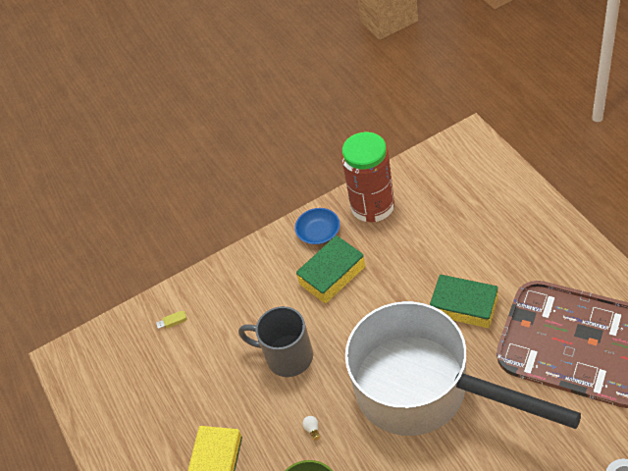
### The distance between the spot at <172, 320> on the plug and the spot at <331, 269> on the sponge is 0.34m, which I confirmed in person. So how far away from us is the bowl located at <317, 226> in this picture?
1.97m

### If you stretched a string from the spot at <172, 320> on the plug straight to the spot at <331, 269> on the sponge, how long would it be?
0.34m

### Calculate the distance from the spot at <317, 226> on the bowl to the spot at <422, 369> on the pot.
0.41m

